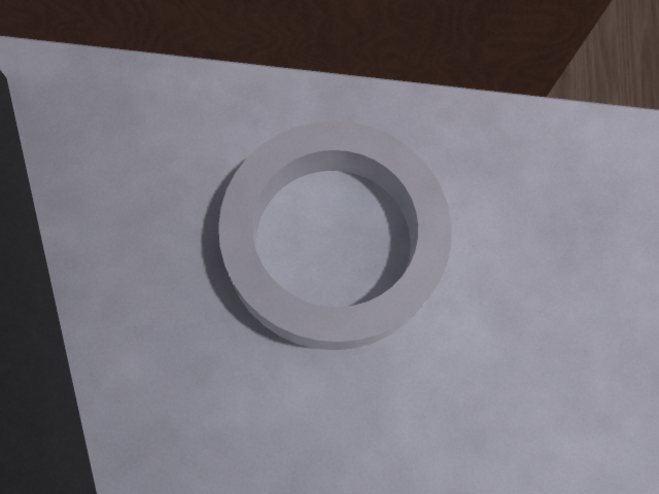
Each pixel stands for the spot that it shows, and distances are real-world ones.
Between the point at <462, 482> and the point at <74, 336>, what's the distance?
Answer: 18.9 centimetres.
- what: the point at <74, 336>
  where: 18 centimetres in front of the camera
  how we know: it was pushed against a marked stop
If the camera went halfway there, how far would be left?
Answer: 9 centimetres.
